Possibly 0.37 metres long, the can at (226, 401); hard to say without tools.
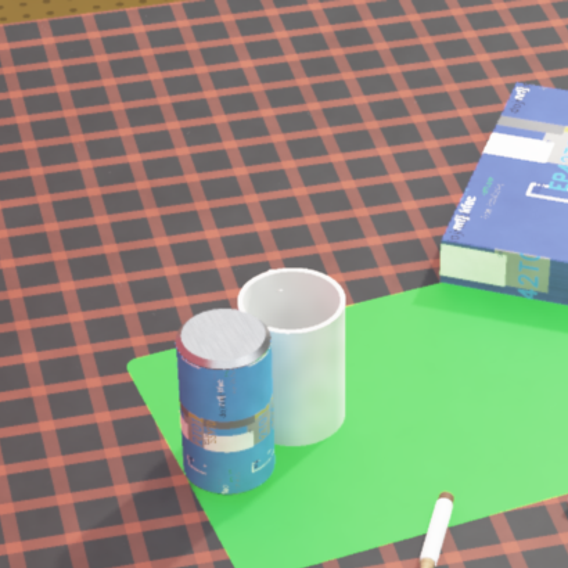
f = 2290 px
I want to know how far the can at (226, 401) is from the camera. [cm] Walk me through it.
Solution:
Real size: about 13.2 cm
Opposite edges: (222, 309), (227, 493)
Apparent size = sqrt((227 - 222)^2 + (493 - 309)^2) = 184 px
Distance = focal length * real size / apparent size = 2290 * 13.2 / 184 = 164.3 cm
